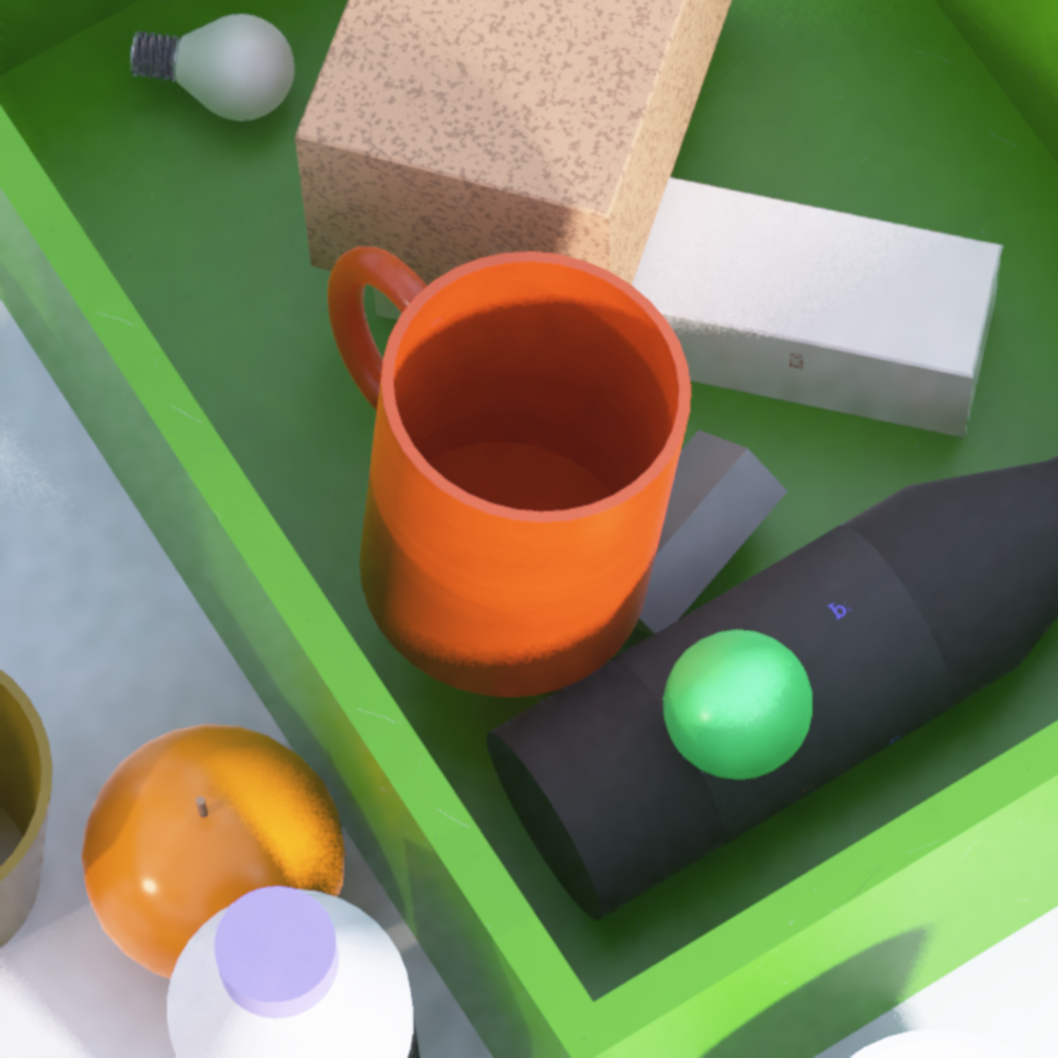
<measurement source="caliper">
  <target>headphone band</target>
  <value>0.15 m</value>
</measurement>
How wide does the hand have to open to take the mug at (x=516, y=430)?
0.08 m
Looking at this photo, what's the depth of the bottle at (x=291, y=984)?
1.2 m
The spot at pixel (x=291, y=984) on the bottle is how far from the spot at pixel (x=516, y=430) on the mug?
0.22 m
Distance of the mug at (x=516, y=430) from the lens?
1.37 m
